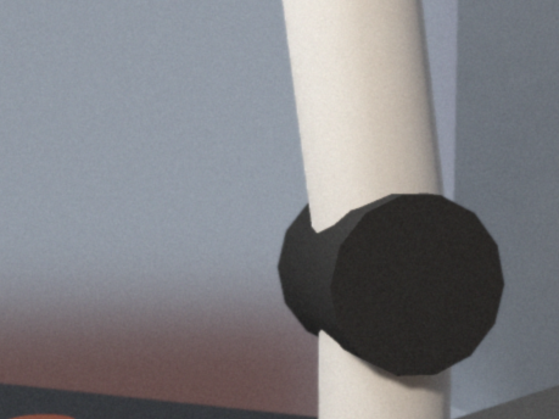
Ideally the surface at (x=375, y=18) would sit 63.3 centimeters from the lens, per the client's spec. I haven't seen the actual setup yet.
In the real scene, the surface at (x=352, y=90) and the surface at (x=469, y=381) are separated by 496.1 centimeters, point to point.
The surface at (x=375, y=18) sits 70.7 centimeters from the camera.
